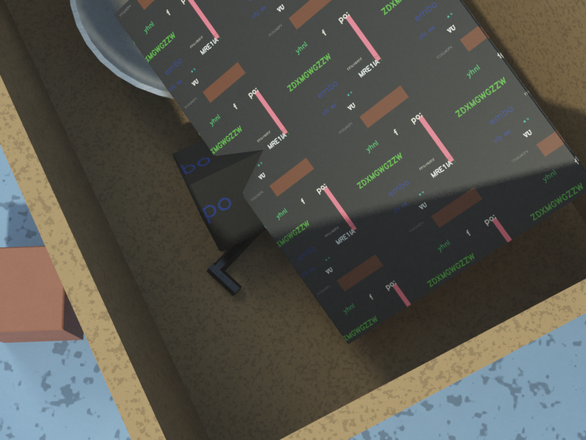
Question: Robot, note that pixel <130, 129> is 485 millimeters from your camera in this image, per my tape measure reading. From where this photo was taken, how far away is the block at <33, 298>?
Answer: about 418 millimeters

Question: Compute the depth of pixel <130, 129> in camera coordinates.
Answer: 485 millimeters

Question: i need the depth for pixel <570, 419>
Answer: about 447 millimeters

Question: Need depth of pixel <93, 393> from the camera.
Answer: about 449 millimeters

